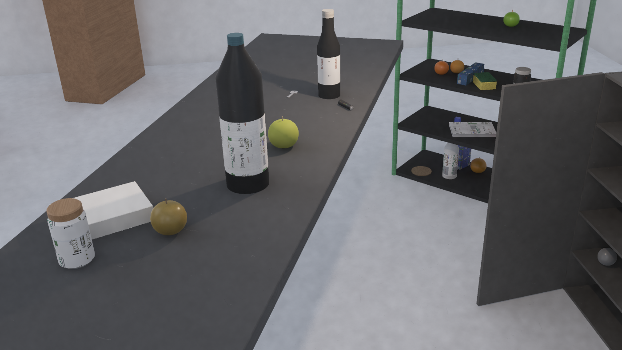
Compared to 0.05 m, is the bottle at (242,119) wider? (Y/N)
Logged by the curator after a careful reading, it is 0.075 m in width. Y
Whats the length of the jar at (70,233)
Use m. approximately 0.103 m
